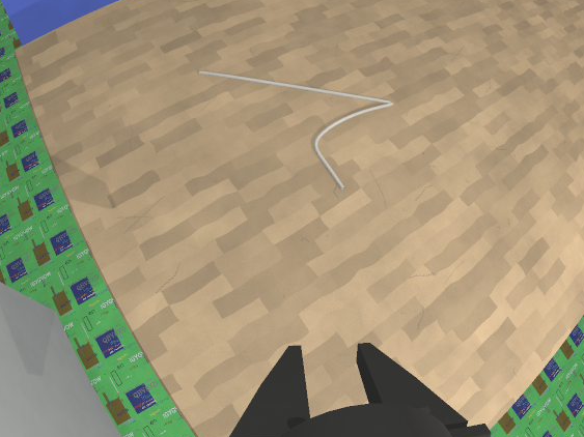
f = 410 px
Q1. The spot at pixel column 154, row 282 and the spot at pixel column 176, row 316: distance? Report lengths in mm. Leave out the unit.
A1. 30

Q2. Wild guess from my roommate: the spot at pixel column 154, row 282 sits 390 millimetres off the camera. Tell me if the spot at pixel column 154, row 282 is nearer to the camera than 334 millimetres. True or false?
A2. True.

